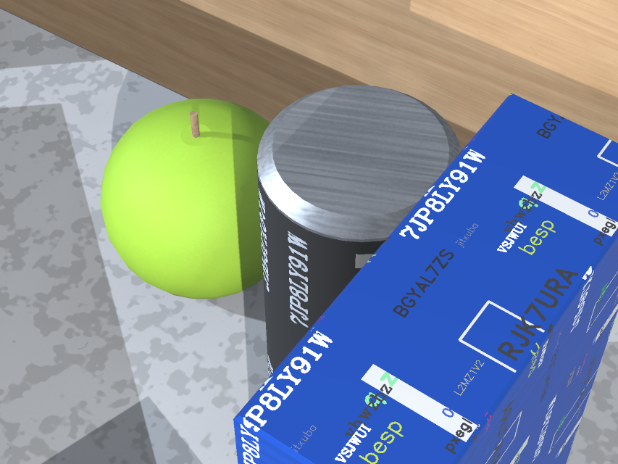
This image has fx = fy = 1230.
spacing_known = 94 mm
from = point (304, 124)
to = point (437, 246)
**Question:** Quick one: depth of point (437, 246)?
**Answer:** 232 mm.

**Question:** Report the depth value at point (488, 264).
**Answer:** 229 mm.

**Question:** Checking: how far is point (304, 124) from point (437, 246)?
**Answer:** 94 mm.

